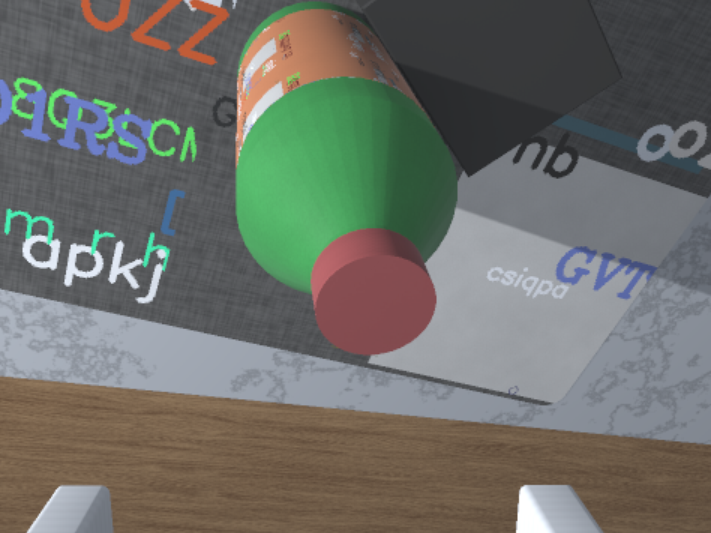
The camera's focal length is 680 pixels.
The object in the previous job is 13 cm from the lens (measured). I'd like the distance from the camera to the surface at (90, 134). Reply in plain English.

31.4 cm or so.

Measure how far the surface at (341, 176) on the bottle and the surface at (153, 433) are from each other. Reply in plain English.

Roughly 160.1 cm.

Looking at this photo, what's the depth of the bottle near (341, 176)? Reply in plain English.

It's roughly 18.3 cm from the lens.

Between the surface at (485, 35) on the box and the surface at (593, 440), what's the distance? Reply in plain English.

I get 182 cm.

